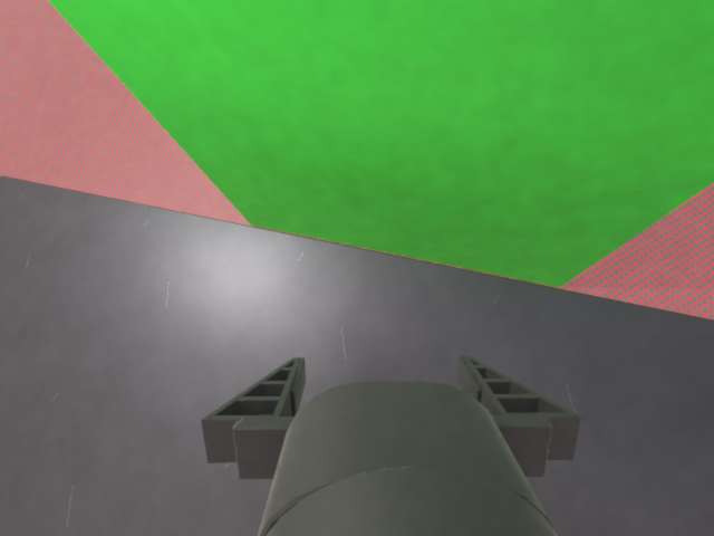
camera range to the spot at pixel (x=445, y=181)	78.1 cm
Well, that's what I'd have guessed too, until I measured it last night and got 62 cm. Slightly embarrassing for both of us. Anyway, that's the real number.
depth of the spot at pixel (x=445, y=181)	62 cm
